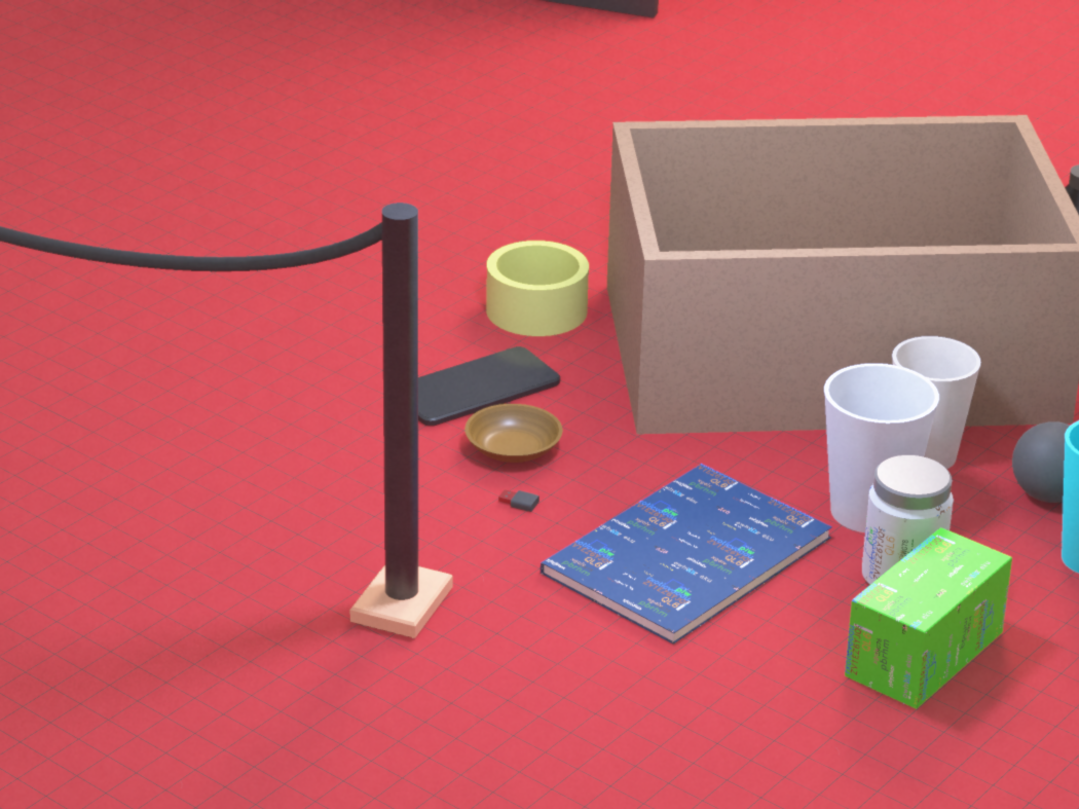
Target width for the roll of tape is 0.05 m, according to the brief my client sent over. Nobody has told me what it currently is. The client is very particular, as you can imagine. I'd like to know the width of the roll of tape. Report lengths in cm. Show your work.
Depth ~ 256.1 cm
Edges: (487, 287), (587, 289)
Apparent size = sqrt((587 - 487)**2 + (289 - 287)**2) = 100 px
Focal length ~ 2830 px
Actual size = depth * apparent size / focal length = 256.1 * 100 / 2830 = 9.0 cm
